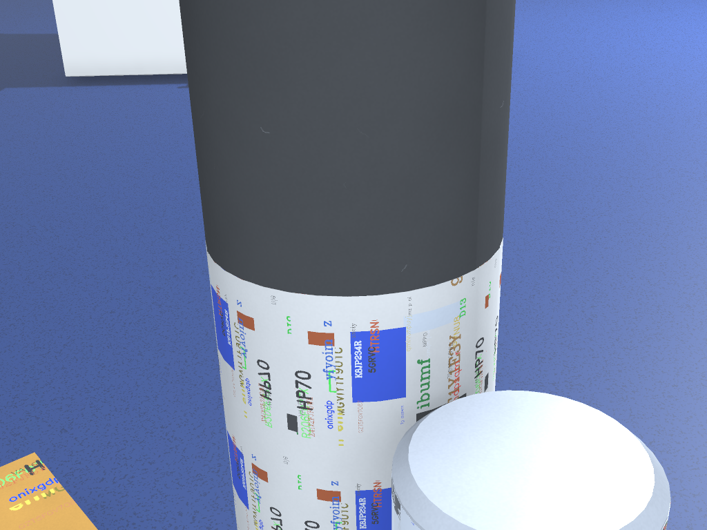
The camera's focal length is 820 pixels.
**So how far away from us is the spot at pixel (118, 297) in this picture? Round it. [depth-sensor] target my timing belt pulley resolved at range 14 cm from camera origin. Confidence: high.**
The spot at pixel (118, 297) sits about 56 cm away.

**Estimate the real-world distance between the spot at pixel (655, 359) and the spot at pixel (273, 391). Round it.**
Somewhere around 31 cm.

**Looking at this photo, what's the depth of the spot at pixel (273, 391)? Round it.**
About 23 cm from the camera.

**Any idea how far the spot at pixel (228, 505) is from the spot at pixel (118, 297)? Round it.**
It comes to 23 cm.

